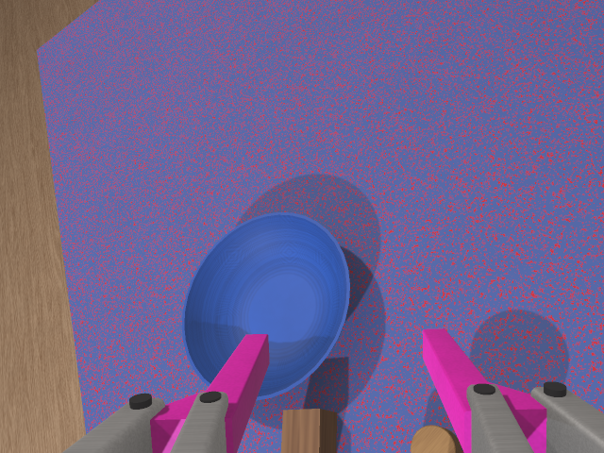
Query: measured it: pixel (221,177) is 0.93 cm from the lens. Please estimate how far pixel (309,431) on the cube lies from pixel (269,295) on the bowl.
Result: 15.2 cm.
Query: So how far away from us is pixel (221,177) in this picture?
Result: That 0.93 cm doesn't fit this picture. I'd estimate 63.1 cm.
